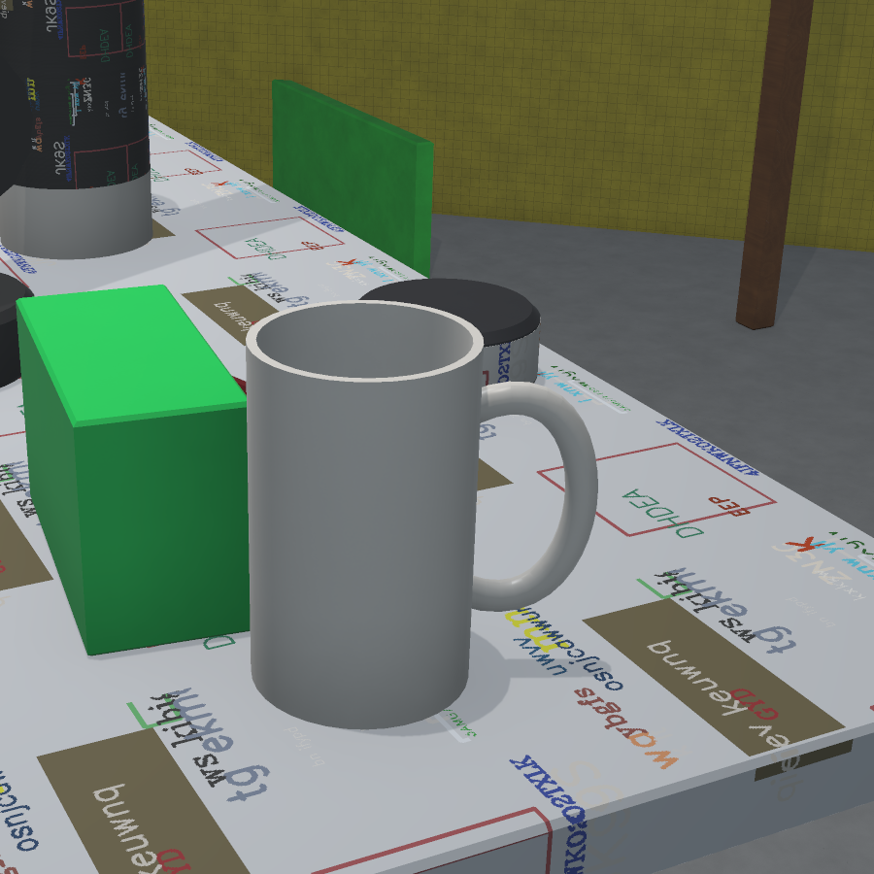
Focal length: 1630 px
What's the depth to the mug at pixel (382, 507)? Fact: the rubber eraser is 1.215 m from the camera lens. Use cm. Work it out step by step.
Real size ≈ 10.4 cm
Endpoints: (249, 516), (596, 510)
Apparent size = √((596 - 249)² + (516 - 510)²) = 347 px
Distance = focal length × real size / apparent size = 1630 × 10.4 / 347 = 48.9 cm
